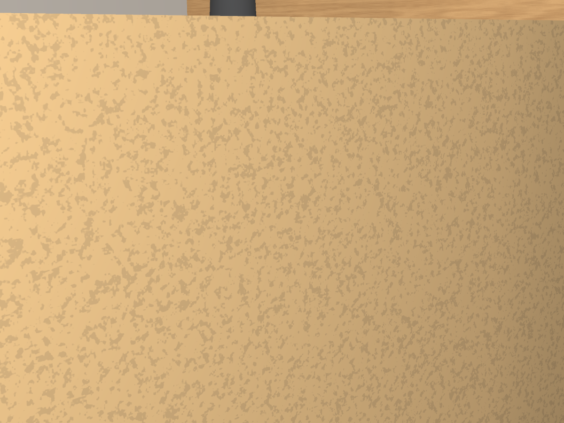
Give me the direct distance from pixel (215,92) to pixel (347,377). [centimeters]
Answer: 9.4
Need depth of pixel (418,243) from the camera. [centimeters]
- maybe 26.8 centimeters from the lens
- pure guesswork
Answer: 26.5
